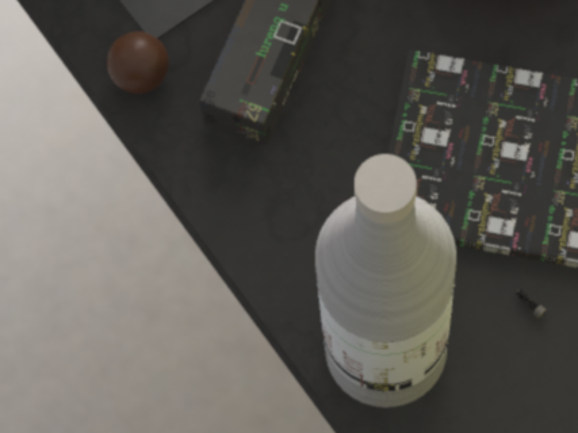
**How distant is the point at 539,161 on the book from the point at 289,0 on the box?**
191 mm

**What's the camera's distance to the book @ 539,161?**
1284 mm

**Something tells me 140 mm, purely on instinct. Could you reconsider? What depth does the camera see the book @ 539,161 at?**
1284 mm

